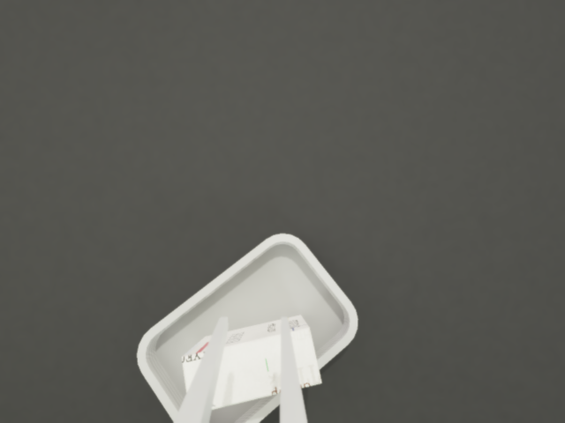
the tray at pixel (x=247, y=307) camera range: 21.9 cm
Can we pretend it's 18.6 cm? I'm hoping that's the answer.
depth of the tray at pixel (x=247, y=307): 21.9 cm
